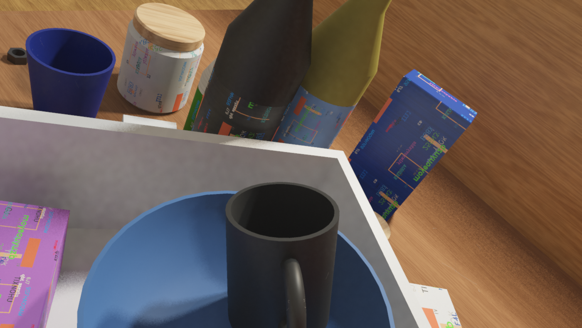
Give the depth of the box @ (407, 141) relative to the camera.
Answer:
I'd say 51.2cm.
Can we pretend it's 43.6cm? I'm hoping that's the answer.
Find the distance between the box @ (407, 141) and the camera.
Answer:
Approximately 51.2cm.
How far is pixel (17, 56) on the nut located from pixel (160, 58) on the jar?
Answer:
That's roughly 16.6cm.
